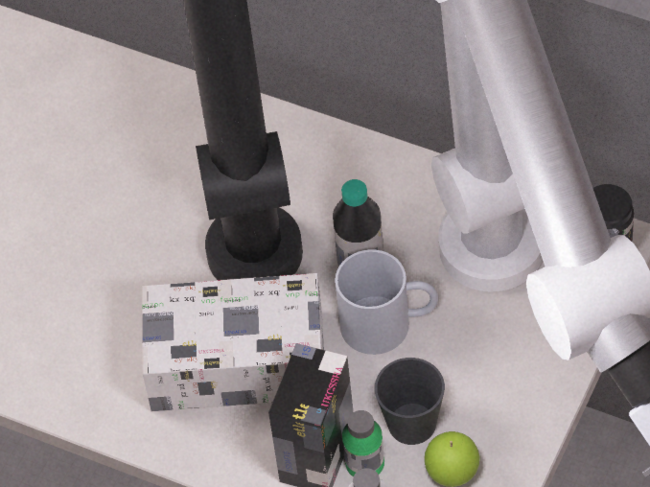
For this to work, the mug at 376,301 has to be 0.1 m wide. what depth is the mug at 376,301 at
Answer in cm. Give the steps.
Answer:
True size: about 11.3 cm
Opposite edges: (339, 266), (407, 331)
Size in pixels = sqrt((407 - 339)^2 + (331 - 266)^2) = 94 px
Focal length: about 2610 px
Distance = focal length * true size / size in pixels = 2610 * 11.3 / 94 = 313.8 cm
